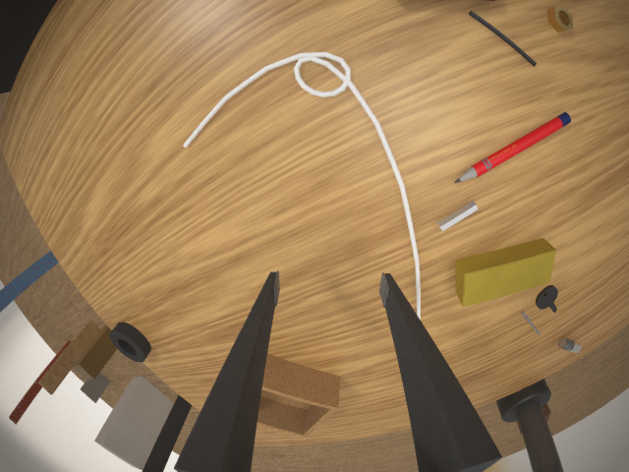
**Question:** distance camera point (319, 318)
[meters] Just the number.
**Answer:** 0.246

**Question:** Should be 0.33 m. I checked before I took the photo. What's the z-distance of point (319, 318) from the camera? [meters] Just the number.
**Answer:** 0.33

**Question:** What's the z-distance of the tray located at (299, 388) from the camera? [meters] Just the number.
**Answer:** 0.341

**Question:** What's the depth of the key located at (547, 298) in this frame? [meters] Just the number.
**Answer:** 0.277

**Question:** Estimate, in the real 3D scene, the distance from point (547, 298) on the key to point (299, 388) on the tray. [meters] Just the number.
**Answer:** 0.367

